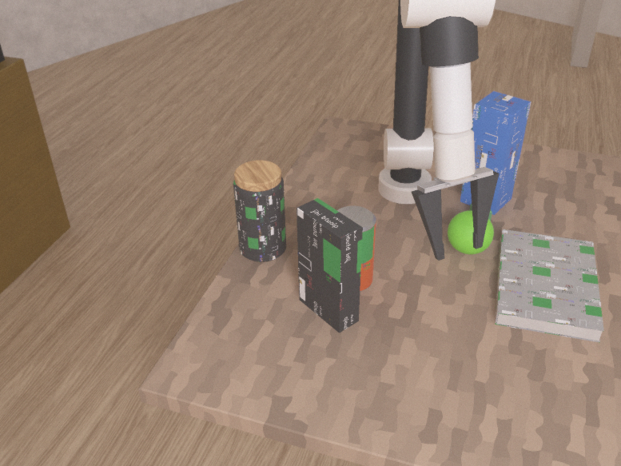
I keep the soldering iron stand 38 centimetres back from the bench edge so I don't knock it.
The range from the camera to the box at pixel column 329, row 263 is 88.9 centimetres.
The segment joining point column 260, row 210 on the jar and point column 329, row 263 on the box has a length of 17.5 centimetres.
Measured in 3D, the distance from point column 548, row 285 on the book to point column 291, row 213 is 45.2 centimetres.
